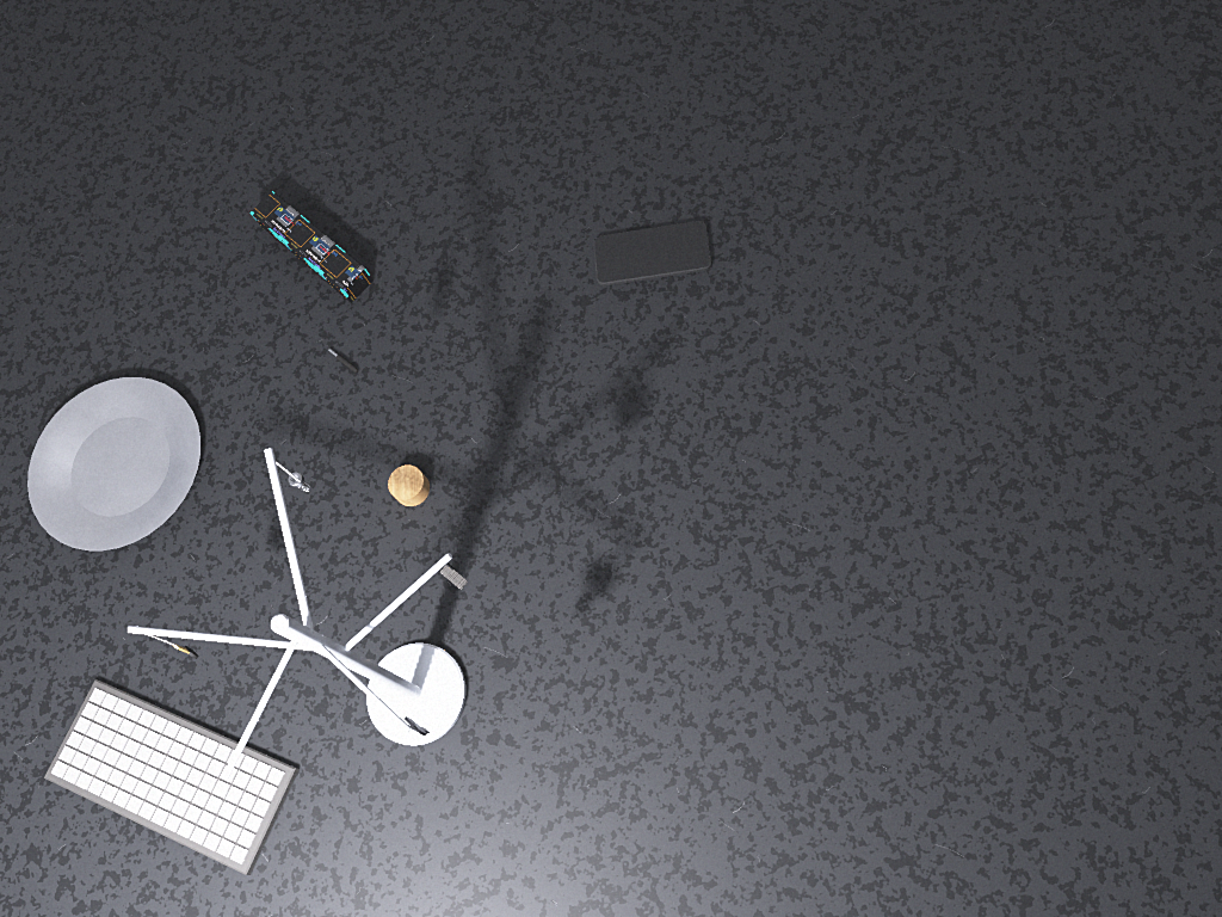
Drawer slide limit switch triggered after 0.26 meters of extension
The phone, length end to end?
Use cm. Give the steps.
Depth: about 158.1 cm
Opposite edges: (596, 261), (709, 244)
Size in pixels = sqrt((709 - 596)^2 + (261 - 244)^2) = 114 px
Focal length: about 1180 px
True size = depth * size in pixels / focal length = 158.1 * 114 / 1180 = 15.3 cm
